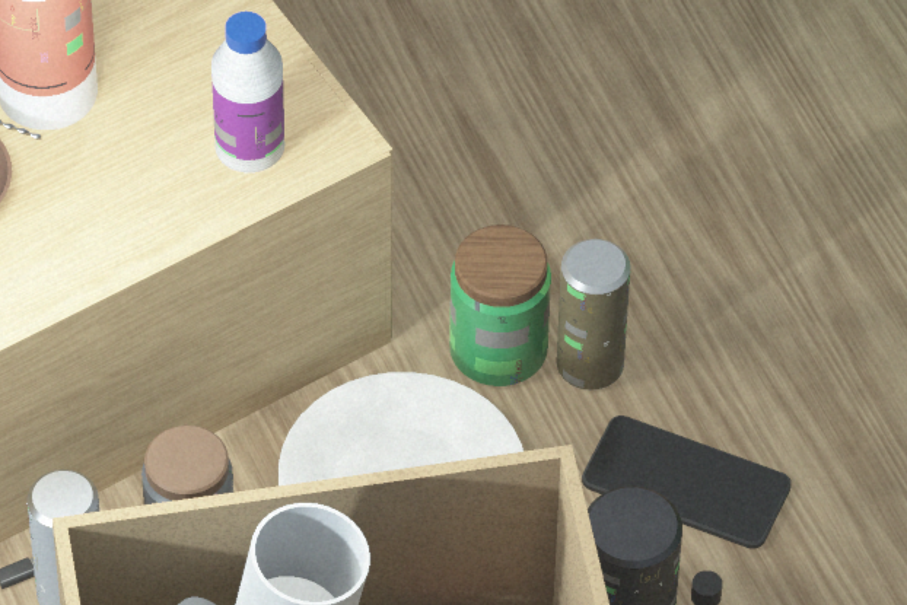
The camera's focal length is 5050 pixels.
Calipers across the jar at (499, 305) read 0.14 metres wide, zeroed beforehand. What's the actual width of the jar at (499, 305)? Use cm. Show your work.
Actual size ≈ 14.0 cm (as stated)
So the width is 14.0 cm.
